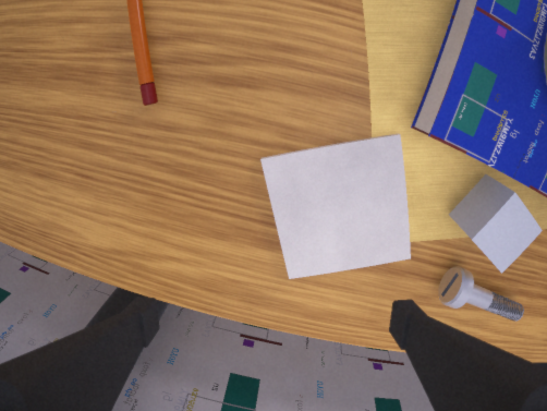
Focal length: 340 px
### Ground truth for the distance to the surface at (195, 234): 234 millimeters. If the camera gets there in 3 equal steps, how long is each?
78 millimeters.

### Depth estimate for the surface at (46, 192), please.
Approximately 235 millimeters.

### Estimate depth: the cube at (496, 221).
Approximately 170 millimeters.

